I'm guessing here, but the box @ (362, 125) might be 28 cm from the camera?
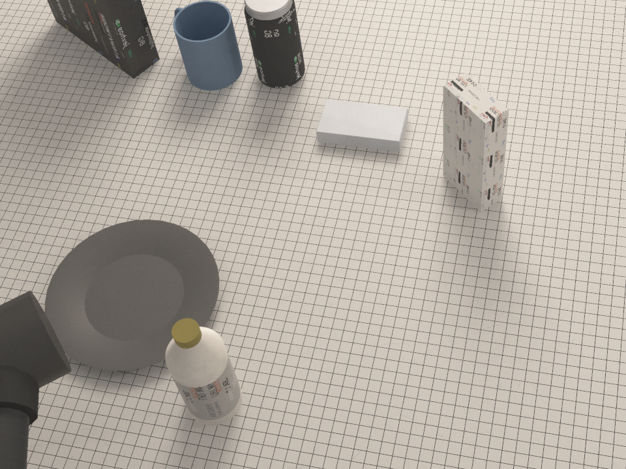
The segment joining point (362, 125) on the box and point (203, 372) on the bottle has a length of 47 cm.
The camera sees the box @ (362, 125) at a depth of 140 cm.
